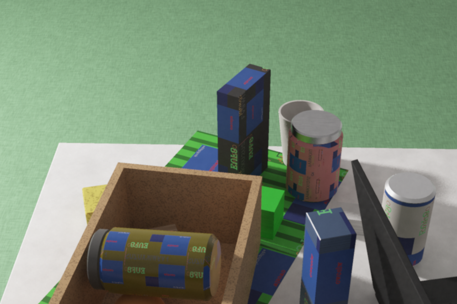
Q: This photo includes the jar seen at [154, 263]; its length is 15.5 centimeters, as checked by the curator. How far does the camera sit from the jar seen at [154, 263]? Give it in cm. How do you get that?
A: True size = 15.5 cm (given)
Edge pixels: (87, 259), (220, 268)
Apparent size = sqrt((220 - 87)**2 + (268 - 259)**2) = 133 px
Focal length ~ 780 px
Depth = focal length * true size / apparent size = 780 * 15.5 / 133 = 90.9 cm
